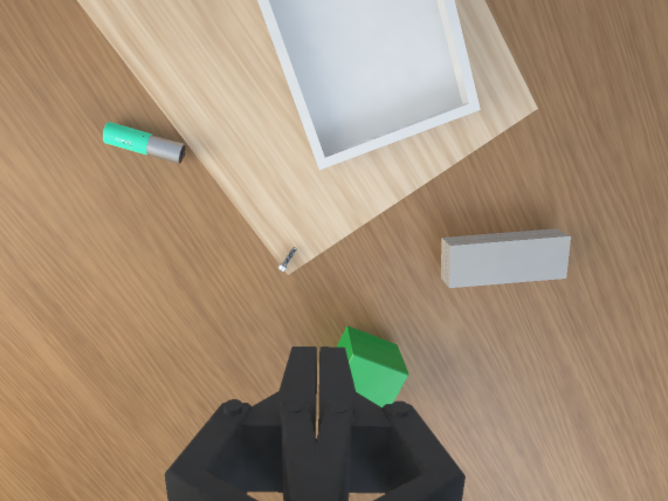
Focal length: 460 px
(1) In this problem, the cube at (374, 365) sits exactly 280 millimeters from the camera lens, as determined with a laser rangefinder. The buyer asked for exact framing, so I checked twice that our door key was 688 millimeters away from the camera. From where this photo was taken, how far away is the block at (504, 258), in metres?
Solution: 0.286
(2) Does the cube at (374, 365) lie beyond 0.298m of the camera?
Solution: no
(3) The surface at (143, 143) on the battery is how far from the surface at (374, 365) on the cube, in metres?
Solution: 0.187
